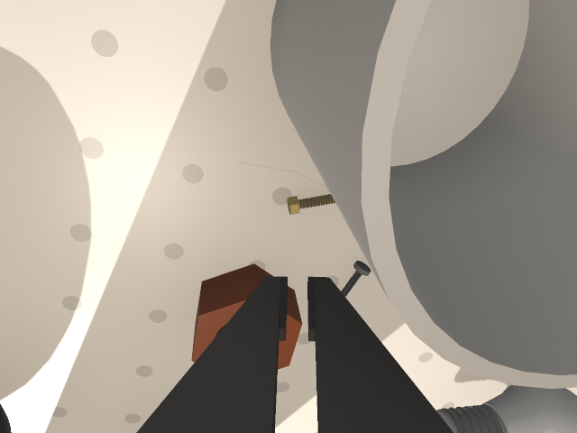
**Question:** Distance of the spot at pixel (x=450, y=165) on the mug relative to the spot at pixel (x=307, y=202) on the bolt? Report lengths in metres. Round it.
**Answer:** 0.05 m

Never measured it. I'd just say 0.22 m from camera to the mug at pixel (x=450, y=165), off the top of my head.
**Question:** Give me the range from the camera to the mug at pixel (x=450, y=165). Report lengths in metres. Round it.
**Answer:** 0.13 m

